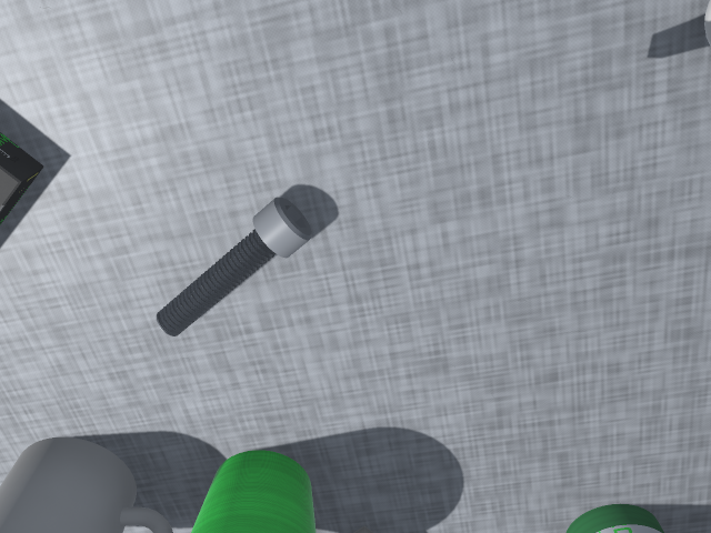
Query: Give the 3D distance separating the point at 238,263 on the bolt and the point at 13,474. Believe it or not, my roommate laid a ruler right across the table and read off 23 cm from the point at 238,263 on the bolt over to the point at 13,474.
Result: 23 cm
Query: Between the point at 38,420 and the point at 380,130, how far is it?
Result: 31.4 cm
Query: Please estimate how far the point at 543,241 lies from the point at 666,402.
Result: 15.3 cm
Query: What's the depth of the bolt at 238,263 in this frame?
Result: 32.8 cm
